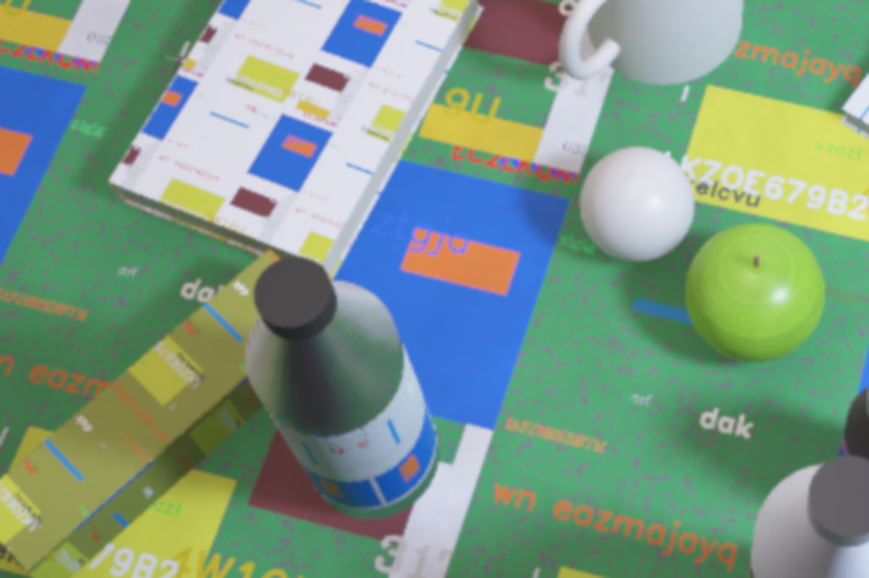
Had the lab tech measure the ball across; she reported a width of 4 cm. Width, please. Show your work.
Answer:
Physical size = 4.0 cm (from the question)
Answer: 4.0 cm
